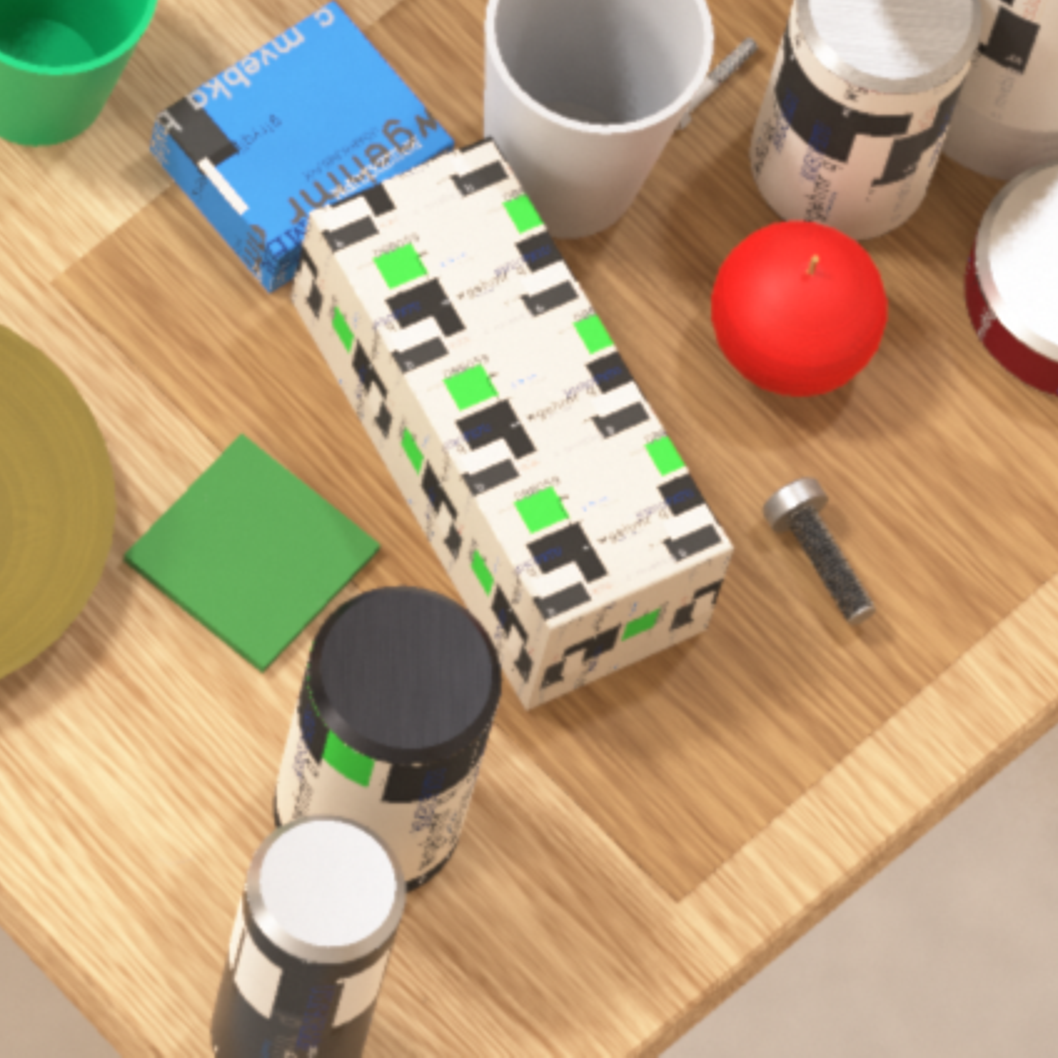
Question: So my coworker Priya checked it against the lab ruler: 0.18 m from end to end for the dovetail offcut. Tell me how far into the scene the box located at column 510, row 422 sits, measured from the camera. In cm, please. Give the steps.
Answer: Physical size ~ 19.0 cm
Opposite edges: (374, 185), (644, 654)
Apparent size = sqrt((644 - 374)**2 + (654 - 185)**2) = 541 px
Focal length ~ 9770 px
Depth = focal length * physical size / apparent size = 9770 * 19.0 / 541 = 343.1 cm
